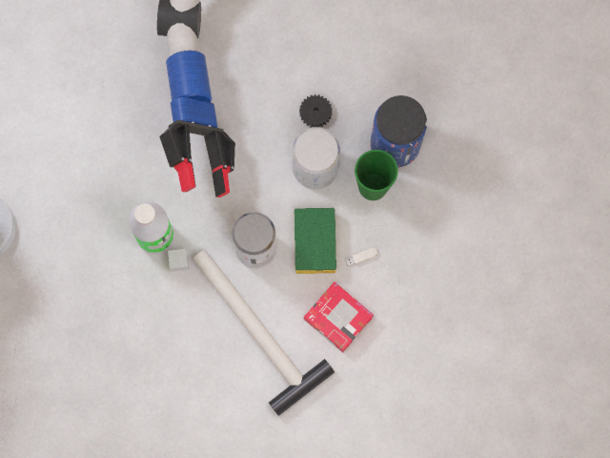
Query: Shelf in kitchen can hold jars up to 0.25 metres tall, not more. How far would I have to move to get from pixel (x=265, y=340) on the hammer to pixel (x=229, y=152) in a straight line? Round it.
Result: 0.3 metres.
